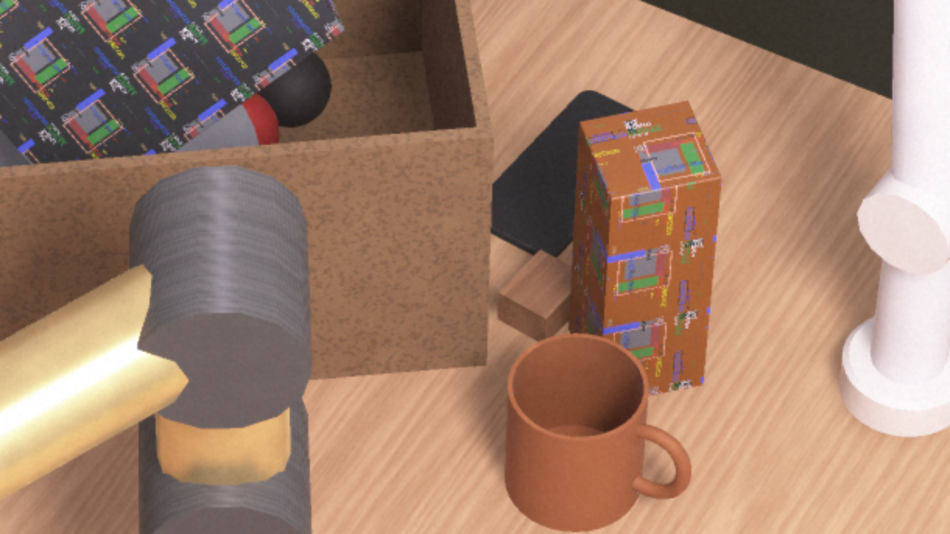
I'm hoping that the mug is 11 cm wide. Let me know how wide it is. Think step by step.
Depth ~ 273.0 cm
Opposite edges: (504, 462), (647, 402)
Apparent size = sqrt((647 - 504)**2 + (462 - 402)**2) = 155 px
Focal length ~ 4290 px
True size = depth * apparent size / focal length = 273.0 * 155 / 4290 = 9.9 cm
